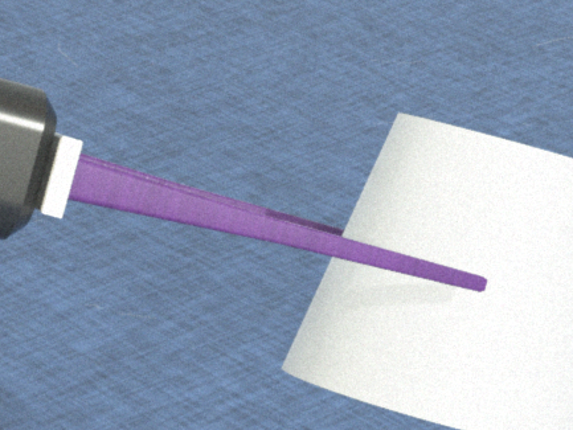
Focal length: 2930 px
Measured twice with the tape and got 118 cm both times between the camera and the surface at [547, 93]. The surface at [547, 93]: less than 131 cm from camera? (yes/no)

yes

